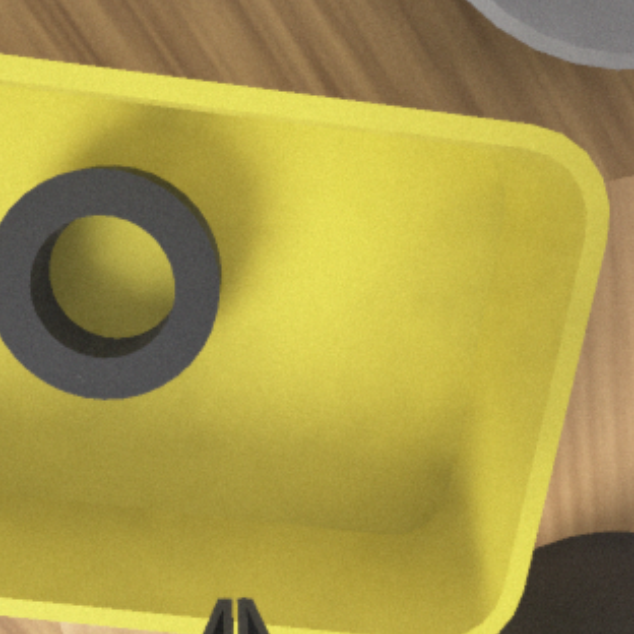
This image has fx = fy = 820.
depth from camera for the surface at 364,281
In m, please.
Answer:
0.202
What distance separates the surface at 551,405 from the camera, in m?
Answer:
0.162
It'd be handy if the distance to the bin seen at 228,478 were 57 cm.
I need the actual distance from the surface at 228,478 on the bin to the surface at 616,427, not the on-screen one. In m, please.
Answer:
0.103
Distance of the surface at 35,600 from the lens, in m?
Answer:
0.162
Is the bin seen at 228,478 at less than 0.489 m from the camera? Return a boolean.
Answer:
True
